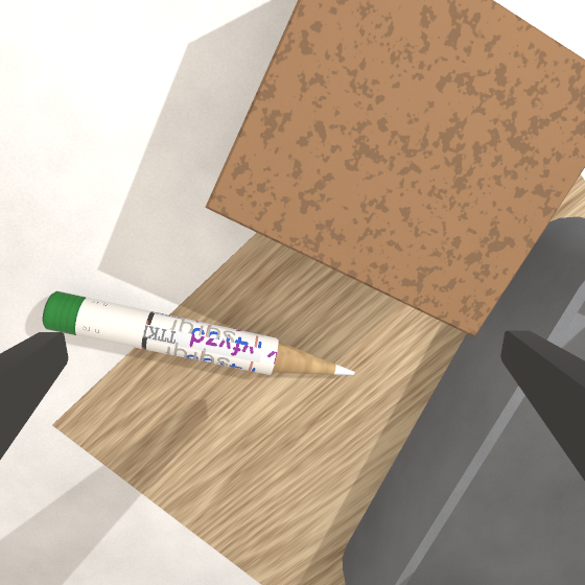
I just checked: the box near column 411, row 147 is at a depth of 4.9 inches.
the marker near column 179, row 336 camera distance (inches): 7
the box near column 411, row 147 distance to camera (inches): 4.9
